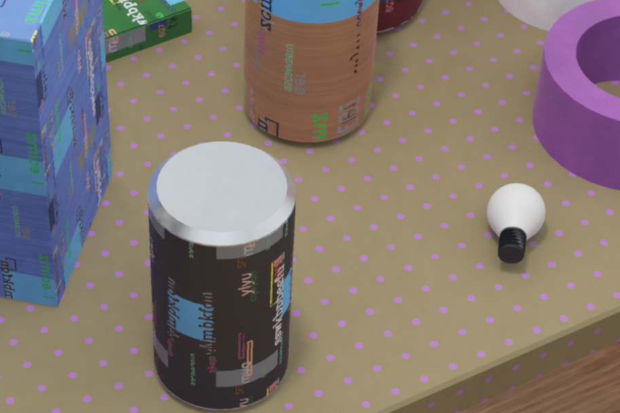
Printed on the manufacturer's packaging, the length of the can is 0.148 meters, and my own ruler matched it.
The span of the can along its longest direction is 0.148 meters.
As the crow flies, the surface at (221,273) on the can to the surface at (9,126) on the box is 0.138 meters.
